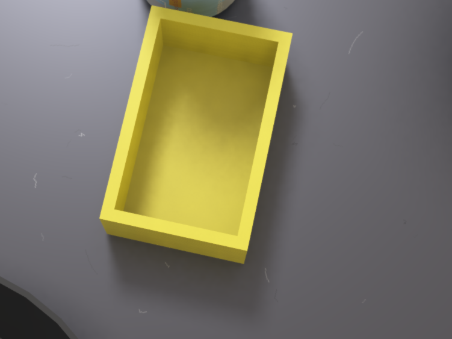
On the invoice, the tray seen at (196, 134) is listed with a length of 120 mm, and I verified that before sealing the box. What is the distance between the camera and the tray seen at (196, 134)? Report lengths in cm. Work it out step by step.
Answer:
True span = 12.0 cm (as stated)
Endpoints: (170, 247), (220, 19)
Span in the image = sqrt((220 - 170)**2 + (247 - 19)**2) = 233 px
Focal length ~ 1070 px
Depth = focal length * true span / span in the image = 1070 * 12.0 / 233 = 55.1 cm
